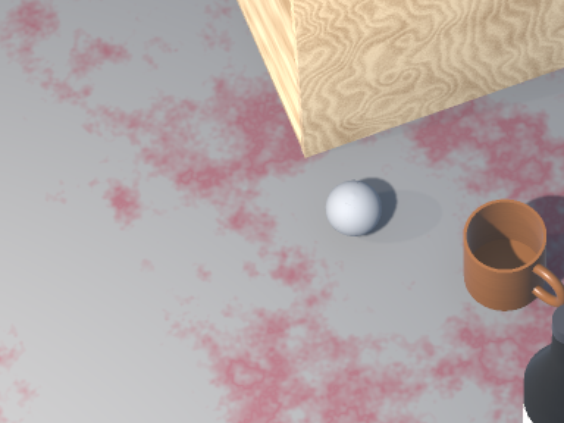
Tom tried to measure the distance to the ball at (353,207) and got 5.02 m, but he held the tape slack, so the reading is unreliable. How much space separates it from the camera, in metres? 4.14 m.
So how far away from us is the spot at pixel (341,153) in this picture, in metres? 4.22 m.
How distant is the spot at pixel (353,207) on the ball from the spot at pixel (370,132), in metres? 0.11 m.
